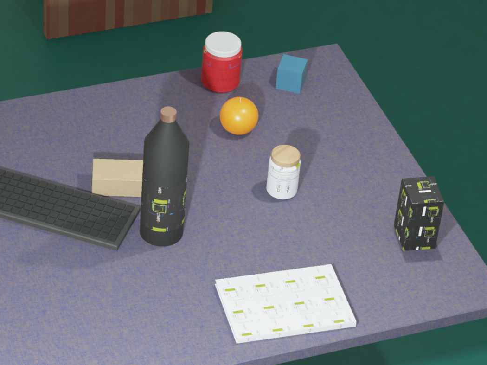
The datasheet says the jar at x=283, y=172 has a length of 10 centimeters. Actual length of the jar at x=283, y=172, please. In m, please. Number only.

0.1

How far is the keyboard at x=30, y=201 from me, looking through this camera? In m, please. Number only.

3.32

